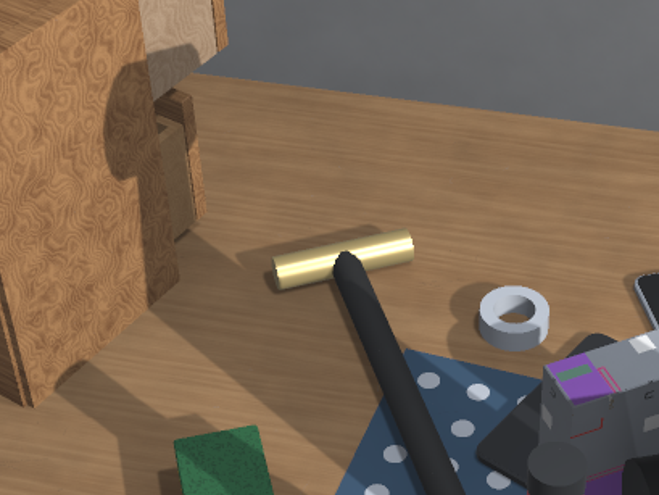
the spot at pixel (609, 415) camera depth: 89.2 centimetres.
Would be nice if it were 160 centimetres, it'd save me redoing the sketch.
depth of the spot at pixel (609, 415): 89.2 centimetres.
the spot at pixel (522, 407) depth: 112.1 centimetres.
